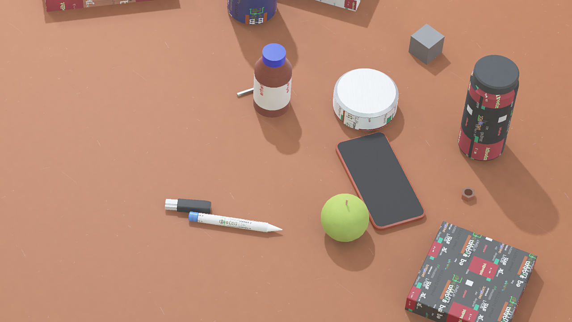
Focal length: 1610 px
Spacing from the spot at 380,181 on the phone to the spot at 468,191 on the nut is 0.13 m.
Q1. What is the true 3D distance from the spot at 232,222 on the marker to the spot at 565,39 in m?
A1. ~0.65 m.

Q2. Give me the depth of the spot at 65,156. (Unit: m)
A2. ~2.37 m.

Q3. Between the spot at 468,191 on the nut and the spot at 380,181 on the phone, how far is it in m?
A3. 0.13 m.

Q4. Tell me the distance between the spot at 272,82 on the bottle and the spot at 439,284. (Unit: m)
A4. ~0.4 m.

